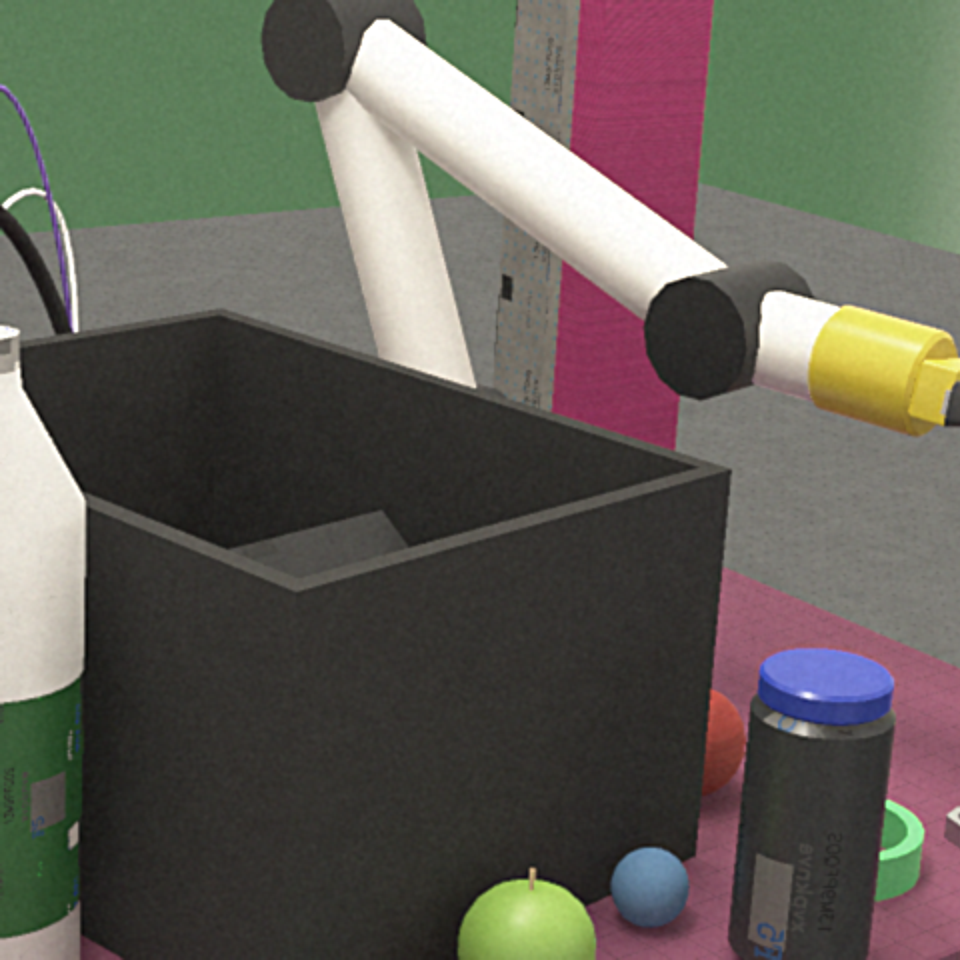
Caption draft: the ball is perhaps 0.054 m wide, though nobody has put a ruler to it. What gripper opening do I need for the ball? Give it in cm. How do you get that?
Distance ≈ 125.1 cm
Edge pixels: (613, 888), (689, 888)
Apparent size = 689 − 613 = 76 px
Focal length ≈ 2490 px
Physical size = distance × apparent size ÷ focal length = 125.1 × 76 ÷ 2490 = 3.8 cm
